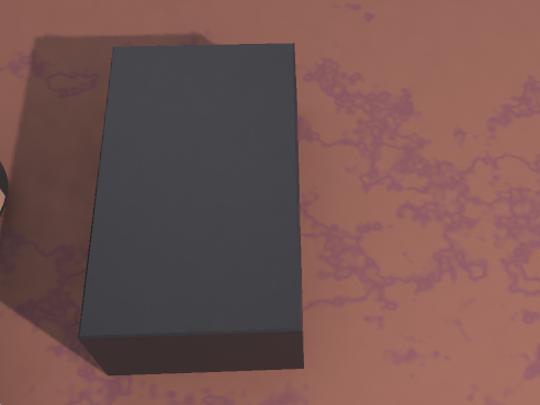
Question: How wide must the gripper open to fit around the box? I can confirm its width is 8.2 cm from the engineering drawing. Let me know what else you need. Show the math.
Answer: Real size = 8.2 cm (your figure)
There's nothing to calculate: the width is 8.2 cm.
